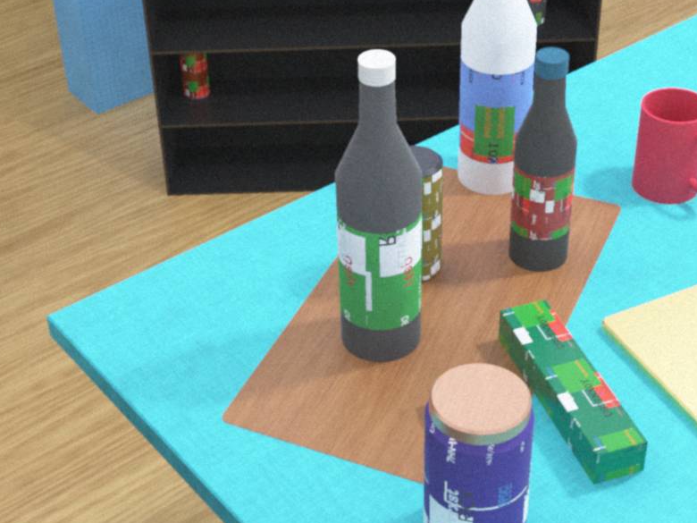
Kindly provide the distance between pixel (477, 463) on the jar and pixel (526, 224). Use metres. 0.392
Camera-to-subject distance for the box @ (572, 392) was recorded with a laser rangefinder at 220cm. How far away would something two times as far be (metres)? 4.4
